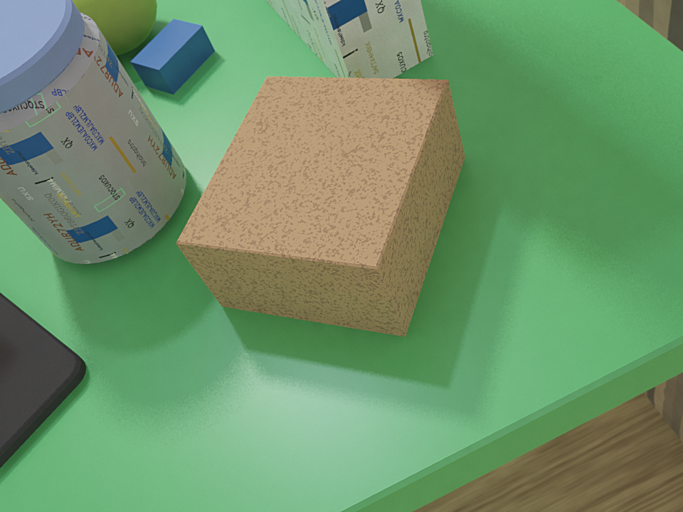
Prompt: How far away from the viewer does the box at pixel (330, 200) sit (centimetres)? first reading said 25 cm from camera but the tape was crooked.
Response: Close to 32.9 cm.

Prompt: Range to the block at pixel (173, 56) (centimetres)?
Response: Approximately 48.7 cm.

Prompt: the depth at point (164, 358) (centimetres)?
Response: The depth is 37.1 cm.

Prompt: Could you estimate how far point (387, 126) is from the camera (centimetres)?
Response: The camera is 34.6 cm from point (387, 126).

